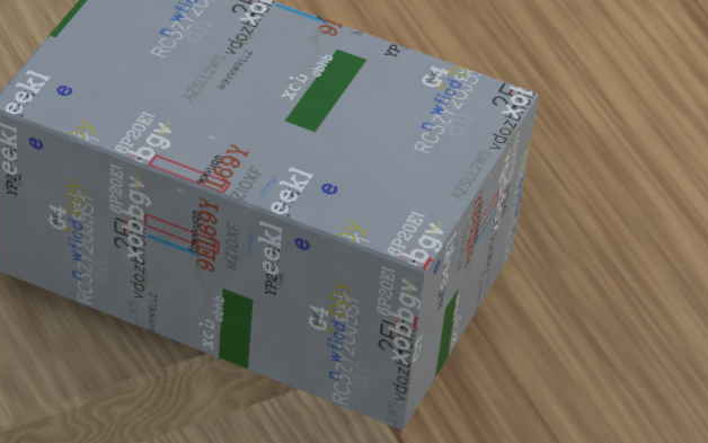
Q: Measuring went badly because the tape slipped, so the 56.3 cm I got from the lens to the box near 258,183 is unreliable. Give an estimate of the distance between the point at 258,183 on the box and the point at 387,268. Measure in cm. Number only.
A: 4.1
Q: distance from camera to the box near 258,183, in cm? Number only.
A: 69.4
